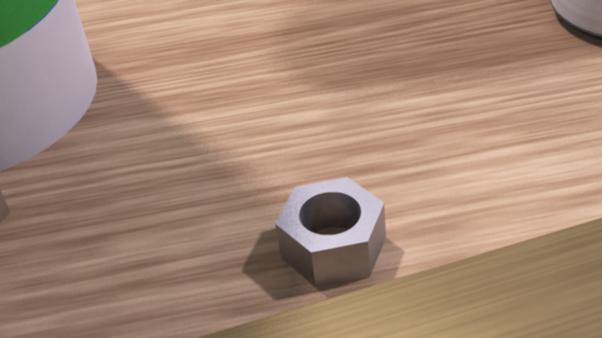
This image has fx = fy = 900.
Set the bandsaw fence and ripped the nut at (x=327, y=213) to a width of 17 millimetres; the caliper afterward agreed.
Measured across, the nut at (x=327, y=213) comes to 17 millimetres.
